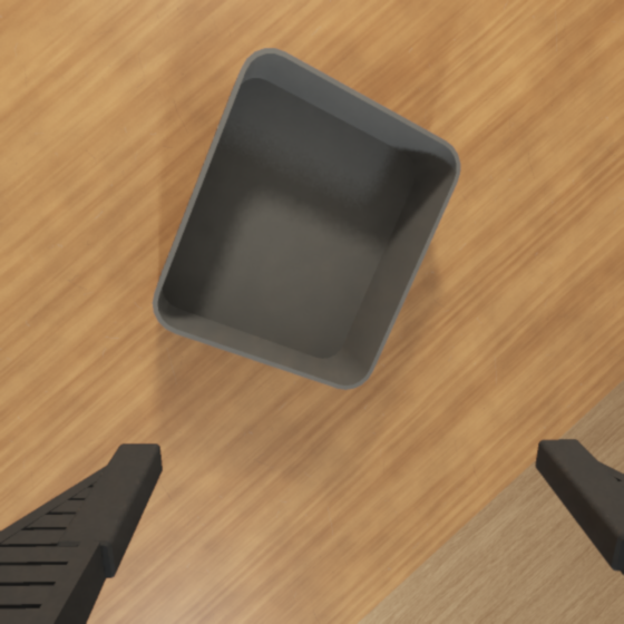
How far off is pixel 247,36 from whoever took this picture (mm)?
Somewhere near 392 mm.
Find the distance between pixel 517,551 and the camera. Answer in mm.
About 1562 mm from the camera.
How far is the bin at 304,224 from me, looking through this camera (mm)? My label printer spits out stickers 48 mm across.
It's roughly 432 mm from the lens.
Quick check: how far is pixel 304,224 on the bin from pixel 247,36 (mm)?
Close to 153 mm.
